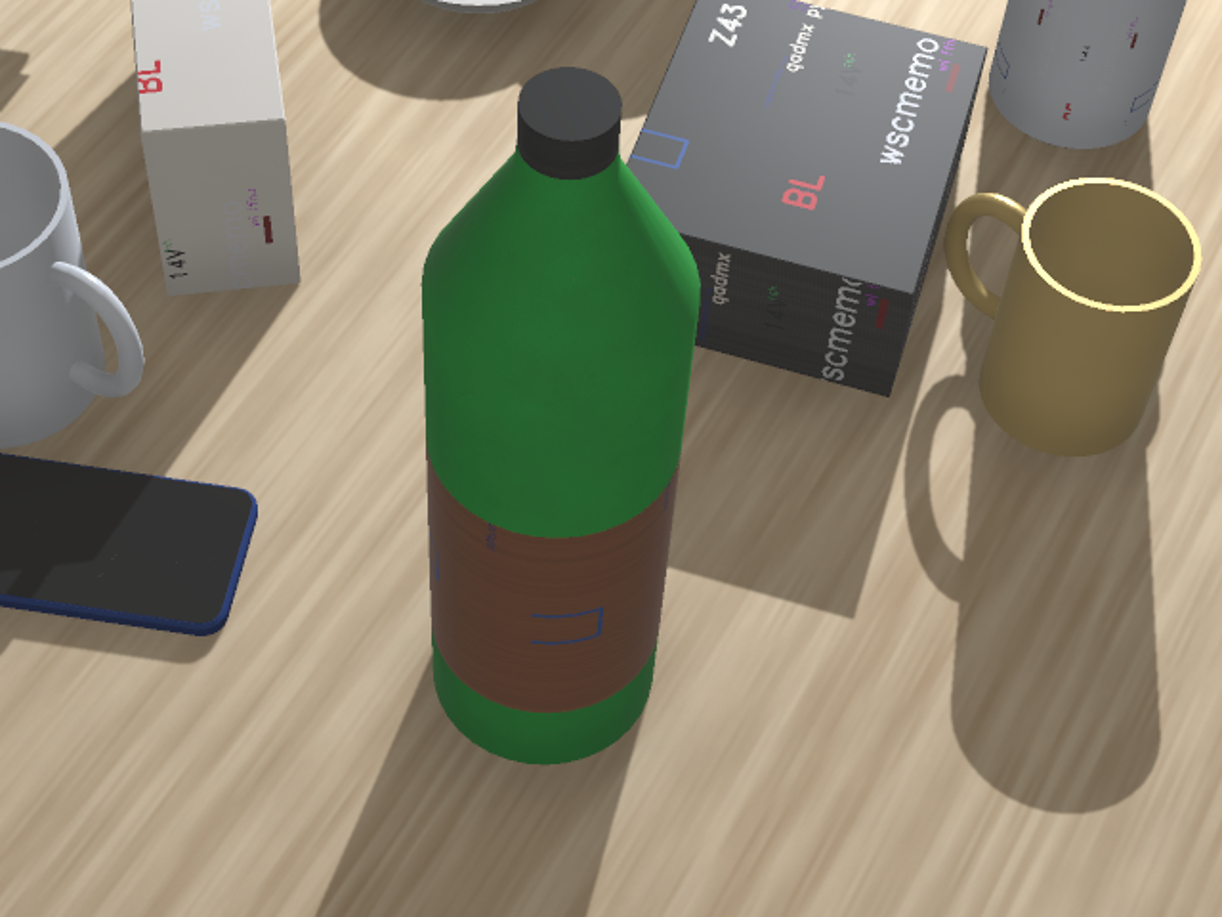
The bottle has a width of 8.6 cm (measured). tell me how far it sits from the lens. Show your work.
Physical size = 8.6 cm (as stated)
Endpoints: (426, 415), (684, 415)
Size in pixels = 684 − 426 = 258 px
Focal length ≈ 2220 px
Depth = focal length × physical size ÷ size in pixels = 2220 × 8.6 ÷ 258 = 74.0 cm
